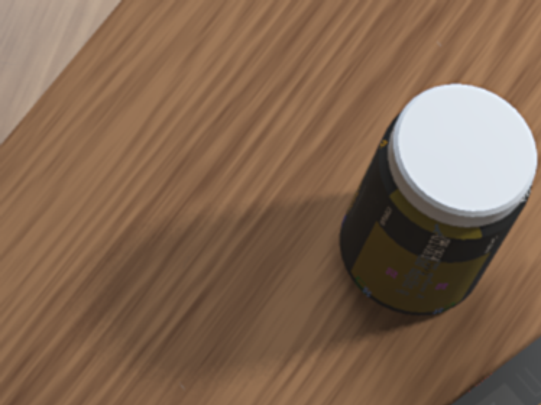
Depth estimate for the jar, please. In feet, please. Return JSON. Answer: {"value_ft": 4}
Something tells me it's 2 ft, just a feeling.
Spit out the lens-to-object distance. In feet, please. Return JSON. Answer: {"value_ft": 4}
